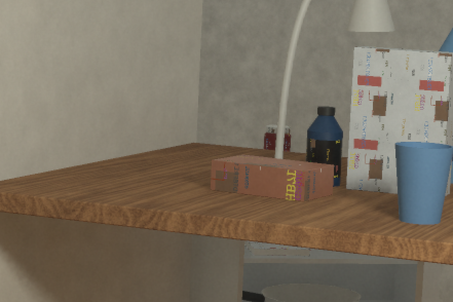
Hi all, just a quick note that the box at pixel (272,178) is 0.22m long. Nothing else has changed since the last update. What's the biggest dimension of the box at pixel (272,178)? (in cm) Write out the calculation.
Physical size ≈ 22.0 cm, as given
No estimate is needed, so the answer is 22.0 cm.
